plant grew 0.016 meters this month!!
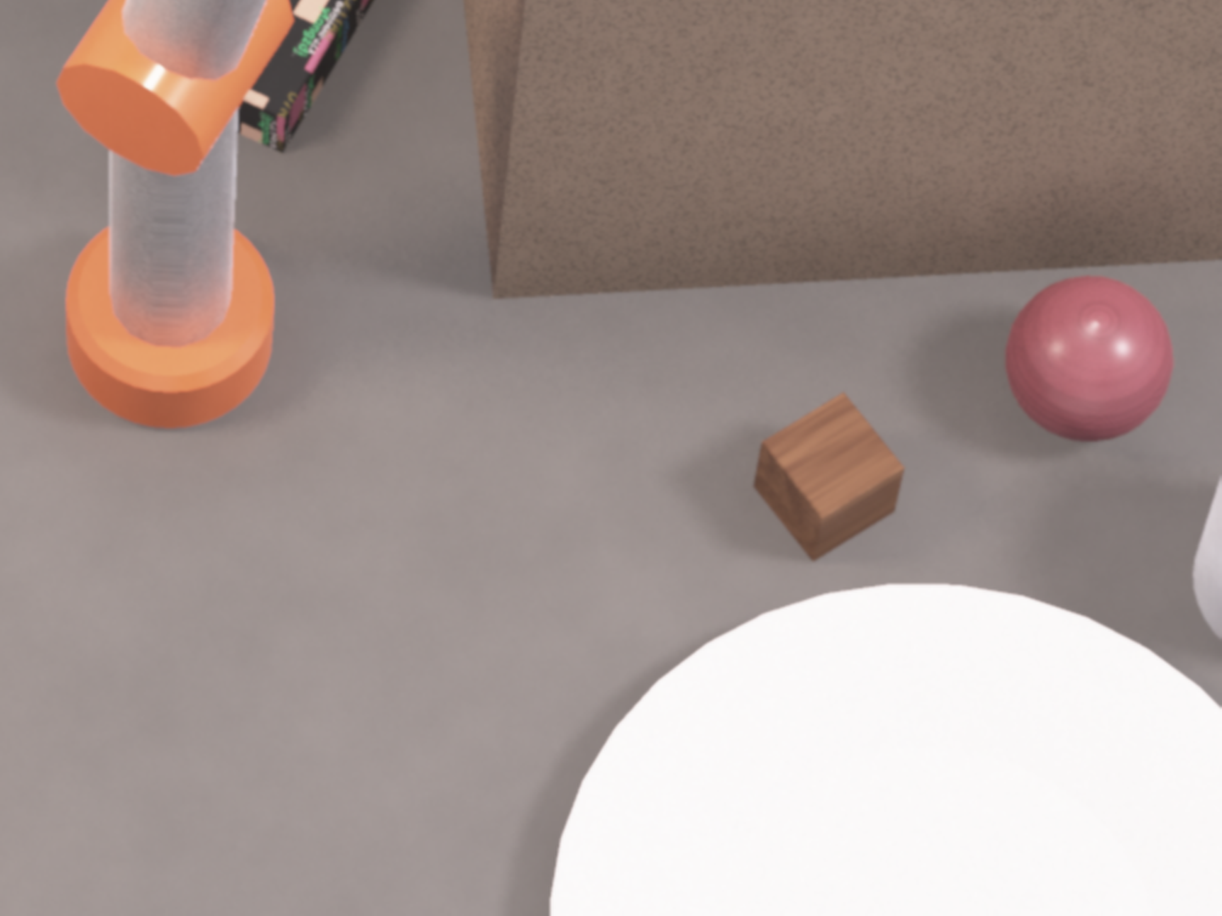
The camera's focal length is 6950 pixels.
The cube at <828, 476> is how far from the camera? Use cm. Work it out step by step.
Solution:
Physical span ≈ 4.4 cm
Endpoints: (778, 516), (878, 437)
Span in the image = √((878 - 778)² + (516 - 437)²) = 127 px
Depth = focal length × physical span / span in the image = 6950 × 4.4 / 127 = 240.8 cm
